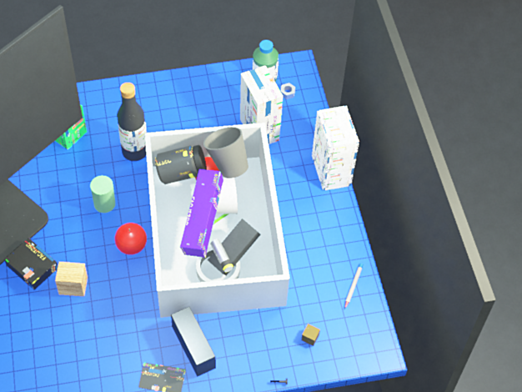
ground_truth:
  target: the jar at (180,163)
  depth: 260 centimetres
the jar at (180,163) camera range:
260 centimetres
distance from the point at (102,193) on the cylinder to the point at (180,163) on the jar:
20 centimetres
